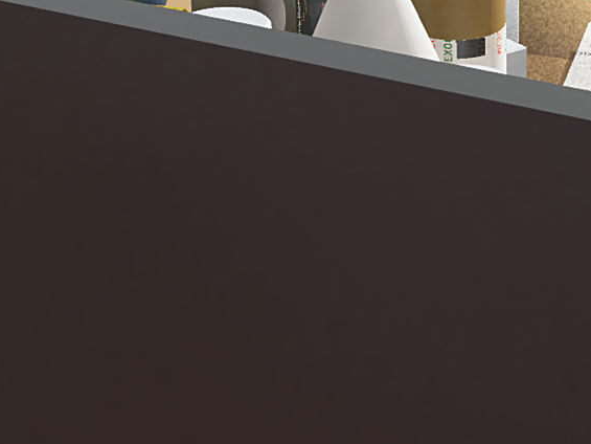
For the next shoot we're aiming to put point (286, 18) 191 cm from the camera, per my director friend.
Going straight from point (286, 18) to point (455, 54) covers 26.8 cm.
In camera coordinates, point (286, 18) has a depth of 159 cm.
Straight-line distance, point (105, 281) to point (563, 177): 19.2 cm.
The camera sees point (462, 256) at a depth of 67.9 cm.
